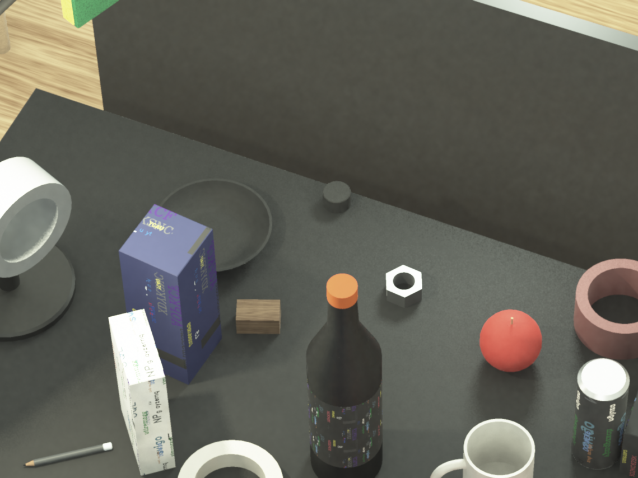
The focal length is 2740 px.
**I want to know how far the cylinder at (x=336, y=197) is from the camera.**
~10.1 feet.

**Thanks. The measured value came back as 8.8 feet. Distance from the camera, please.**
8.8 feet.

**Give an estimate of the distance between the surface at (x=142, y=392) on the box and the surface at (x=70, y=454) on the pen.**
~0.5 feet.

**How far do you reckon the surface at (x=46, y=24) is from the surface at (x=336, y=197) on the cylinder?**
~3.6 feet.

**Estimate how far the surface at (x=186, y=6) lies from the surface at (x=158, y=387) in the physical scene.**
~1.8 feet.

